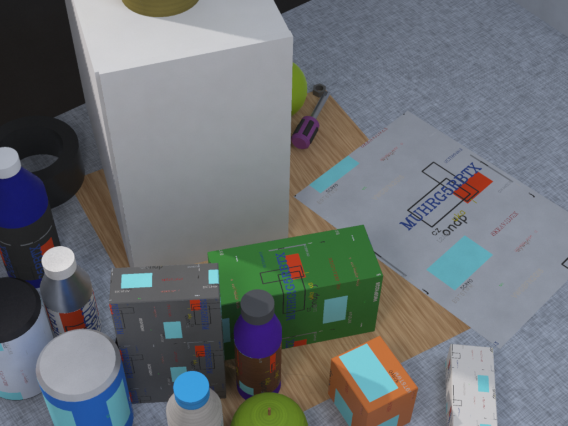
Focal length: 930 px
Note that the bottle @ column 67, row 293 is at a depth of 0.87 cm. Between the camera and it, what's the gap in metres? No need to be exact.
Roughly 0.87 metres. The 0.87 cm figure must have the wrong number or unit.

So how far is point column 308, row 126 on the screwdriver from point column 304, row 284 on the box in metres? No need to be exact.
roughly 0.3 metres

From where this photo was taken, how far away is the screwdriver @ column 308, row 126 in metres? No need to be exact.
roughly 1.13 metres

